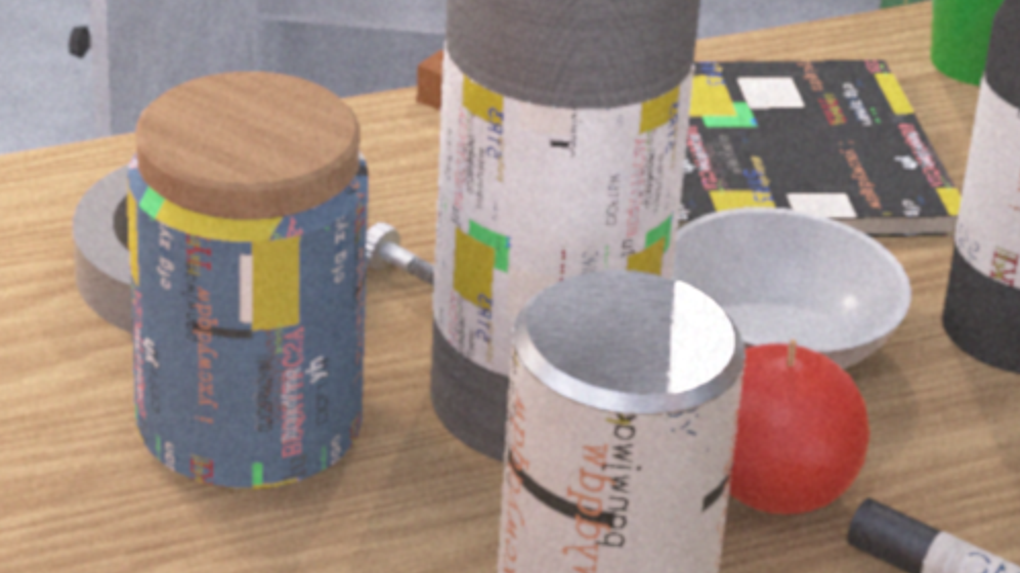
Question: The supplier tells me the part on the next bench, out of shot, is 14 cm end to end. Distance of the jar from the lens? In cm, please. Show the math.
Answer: Actual span ~ 14.9 cm
Edge pixels: (247, 72), (247, 488)
Span in the image = 488 - 72 = 416 px
Focal length ~ 2190 px
Depth = focal length * actual span / span in the image = 2190 * 14.9 / 416 = 78.4 cm
